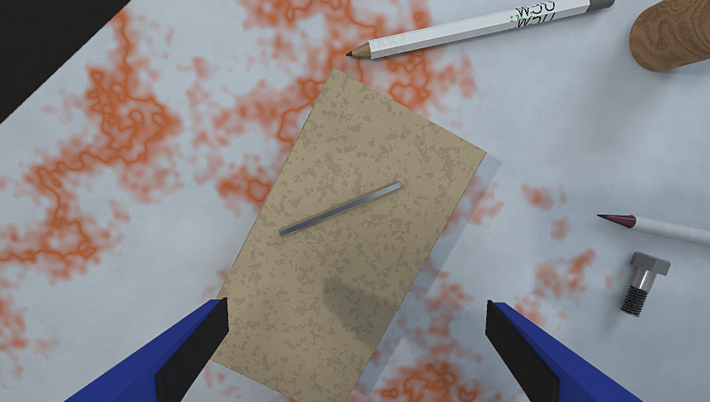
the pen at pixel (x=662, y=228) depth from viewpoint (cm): 20.5
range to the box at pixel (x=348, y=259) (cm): 17.3
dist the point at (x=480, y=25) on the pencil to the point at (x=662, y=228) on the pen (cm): 15.7
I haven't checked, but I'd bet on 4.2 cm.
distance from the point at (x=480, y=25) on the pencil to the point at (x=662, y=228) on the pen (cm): 15.7
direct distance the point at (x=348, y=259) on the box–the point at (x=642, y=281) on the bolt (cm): 17.4
